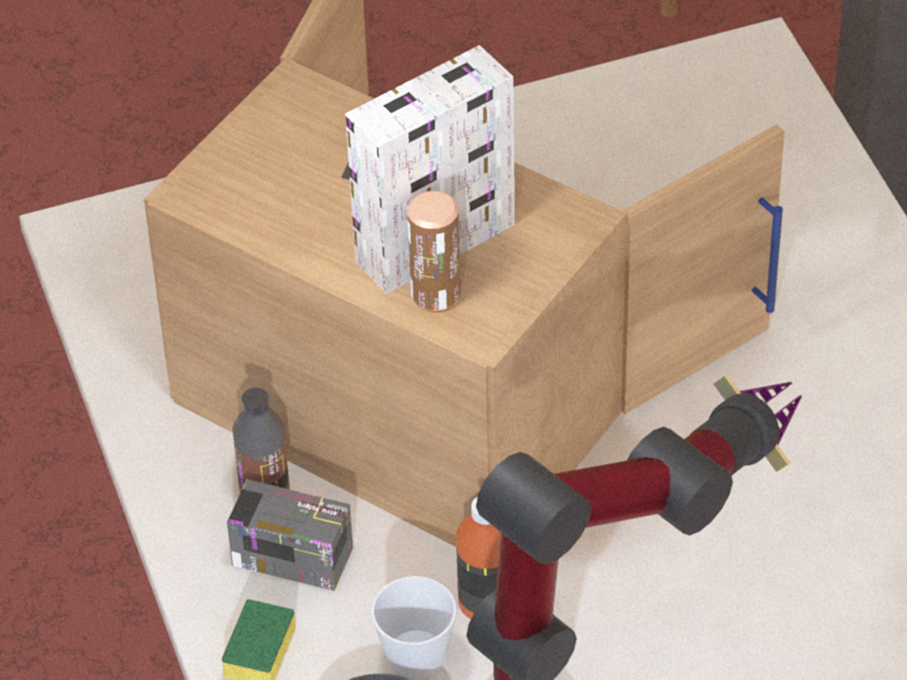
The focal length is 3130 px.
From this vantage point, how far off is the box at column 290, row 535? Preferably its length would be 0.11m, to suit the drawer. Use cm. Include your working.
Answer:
Actual size ≈ 14.5 cm
Endpoints: (228, 519), (352, 550)
Apparent size = √((352 - 228)² + (550 - 519)²) = 128 px
Depth = focal length · actual size / apparent size = 3130 · 14.5 / 128 = 354.6 cm
